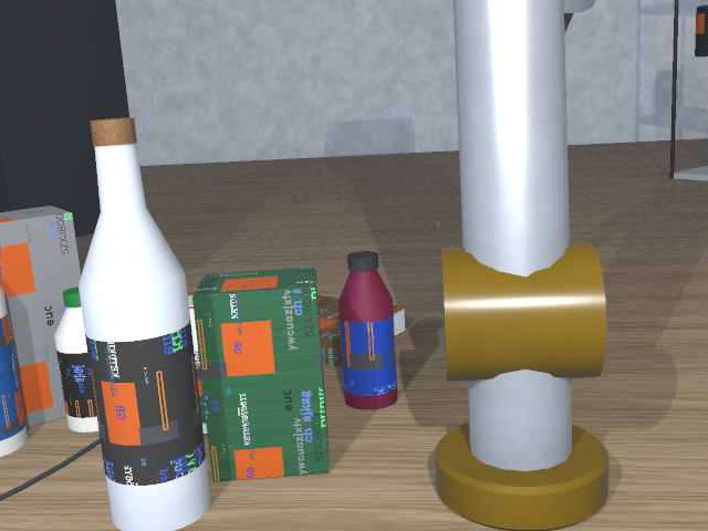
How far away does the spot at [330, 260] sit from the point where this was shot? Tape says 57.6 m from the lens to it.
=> I think there's been a mix-up: it looks like 57.6 inches, not 57.6 m.
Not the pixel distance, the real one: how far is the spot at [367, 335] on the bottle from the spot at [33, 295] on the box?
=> Around 12.9 inches.
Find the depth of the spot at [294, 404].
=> Around 26.4 inches.
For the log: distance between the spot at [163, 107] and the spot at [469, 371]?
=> Around 115.7 inches.
